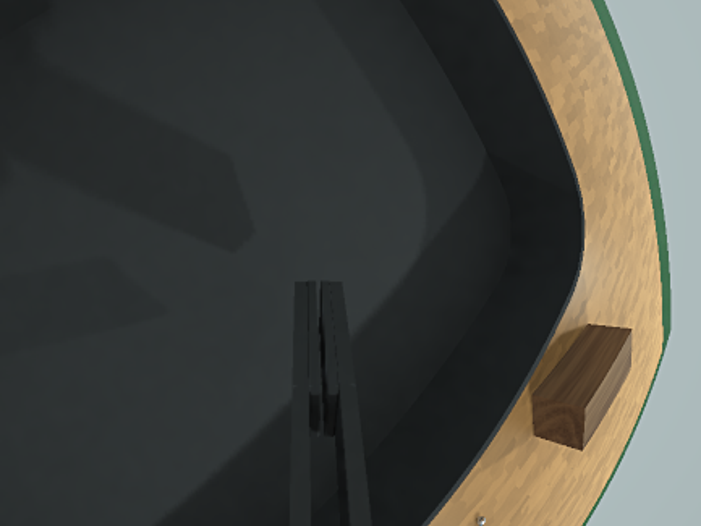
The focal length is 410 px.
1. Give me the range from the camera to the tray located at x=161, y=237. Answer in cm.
10.8
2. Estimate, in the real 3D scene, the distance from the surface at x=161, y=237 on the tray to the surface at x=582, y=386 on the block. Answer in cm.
25.5
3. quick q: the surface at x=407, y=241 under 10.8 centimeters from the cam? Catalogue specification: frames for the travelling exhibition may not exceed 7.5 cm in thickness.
no
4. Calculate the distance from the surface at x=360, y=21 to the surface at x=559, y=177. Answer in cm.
11.5
